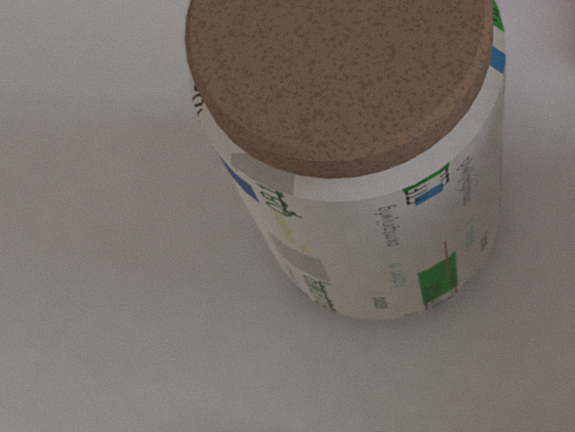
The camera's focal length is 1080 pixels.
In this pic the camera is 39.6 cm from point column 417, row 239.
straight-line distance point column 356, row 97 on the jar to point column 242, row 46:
4.2 cm
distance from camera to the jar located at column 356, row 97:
33.4 cm
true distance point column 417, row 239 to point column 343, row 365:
11.1 cm
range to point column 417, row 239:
39.6 cm
